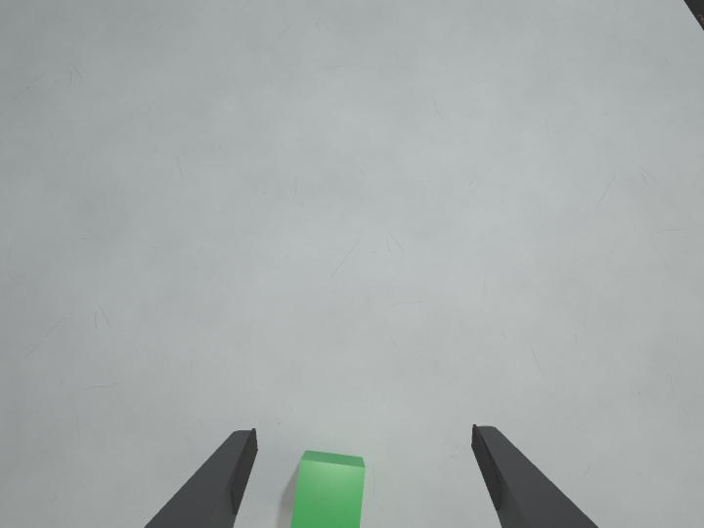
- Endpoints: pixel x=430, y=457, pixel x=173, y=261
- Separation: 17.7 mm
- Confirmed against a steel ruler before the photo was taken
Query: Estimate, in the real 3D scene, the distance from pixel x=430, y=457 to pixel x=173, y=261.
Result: 17.7 mm can't be right. It looks like about 17.7 cm.
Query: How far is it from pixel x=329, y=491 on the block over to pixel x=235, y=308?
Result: ~10.6 cm
